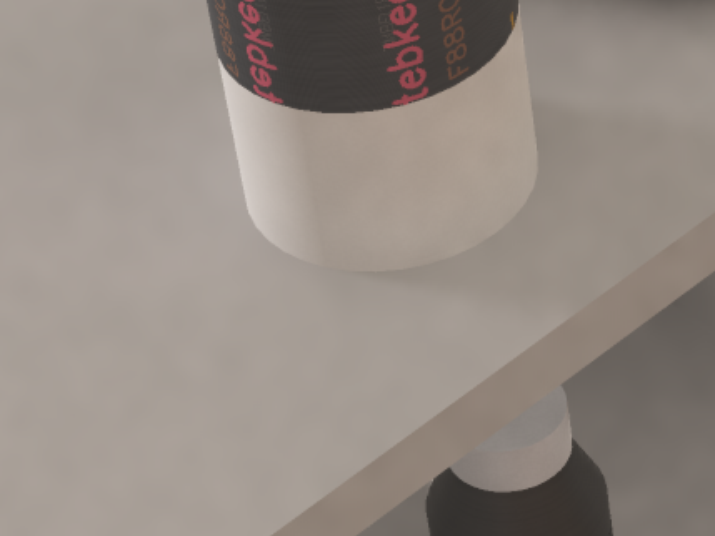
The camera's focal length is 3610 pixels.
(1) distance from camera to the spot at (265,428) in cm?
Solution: 68 cm.
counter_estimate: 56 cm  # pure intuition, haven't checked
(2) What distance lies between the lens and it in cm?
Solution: 68 cm.
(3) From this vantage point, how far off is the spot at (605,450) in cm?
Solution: 97.6 cm.
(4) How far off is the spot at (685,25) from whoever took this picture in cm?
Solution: 75.9 cm.
